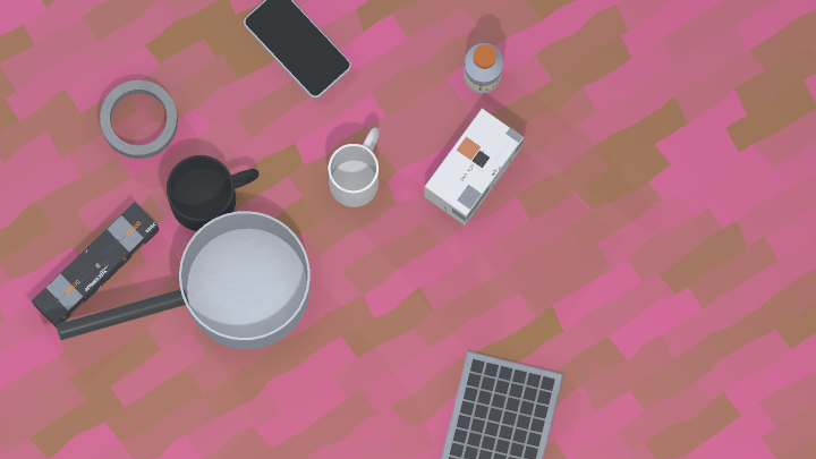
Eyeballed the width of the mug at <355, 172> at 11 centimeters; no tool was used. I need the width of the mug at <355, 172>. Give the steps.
Distance ≈ 465.1 cm
Opposite edges: (329, 166), (377, 168)
Apparent span = √((377 − 329)² + (168 − 166)²) = 48 px
Focal length ≈ 3510 px
Real span = distance × apparent span / focal length = 465.1 × 48 / 3510 = 6.4 cm
